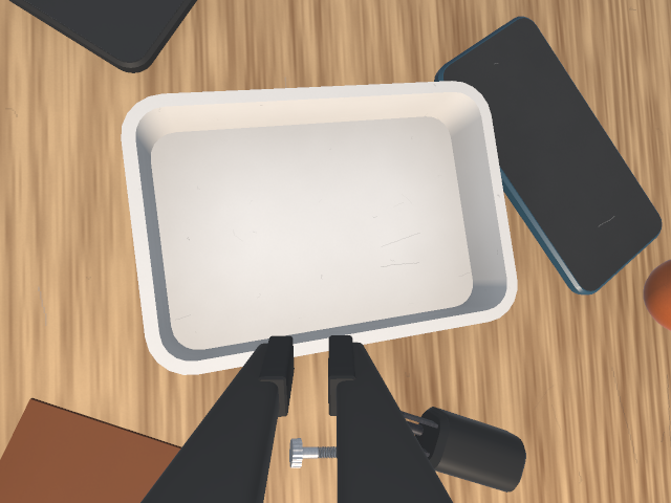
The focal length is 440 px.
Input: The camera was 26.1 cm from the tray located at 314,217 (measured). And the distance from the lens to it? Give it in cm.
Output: 26.1 cm
